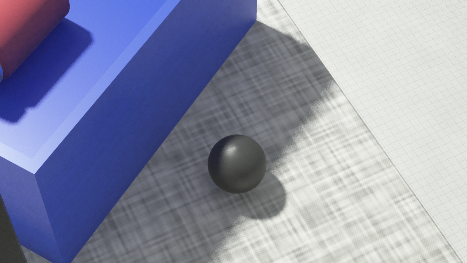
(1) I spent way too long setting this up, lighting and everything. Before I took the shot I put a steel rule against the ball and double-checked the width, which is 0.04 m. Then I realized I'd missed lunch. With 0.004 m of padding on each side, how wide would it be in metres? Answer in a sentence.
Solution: That comes to 0.048 m.
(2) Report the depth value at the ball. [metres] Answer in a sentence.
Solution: In camera coordinates, the ball has a depth of 0.63 m.
